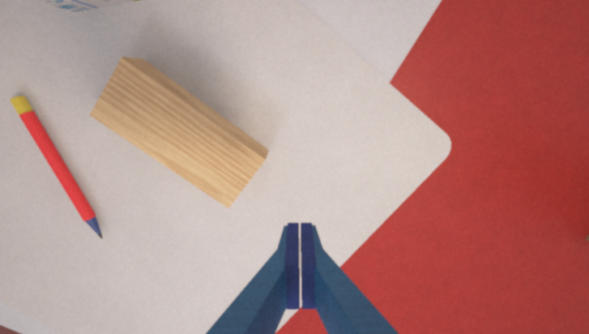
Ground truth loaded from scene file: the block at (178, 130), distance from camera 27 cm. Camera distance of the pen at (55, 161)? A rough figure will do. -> 31 cm
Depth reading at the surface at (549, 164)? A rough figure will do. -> 145 cm
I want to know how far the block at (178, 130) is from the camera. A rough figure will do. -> 27 cm
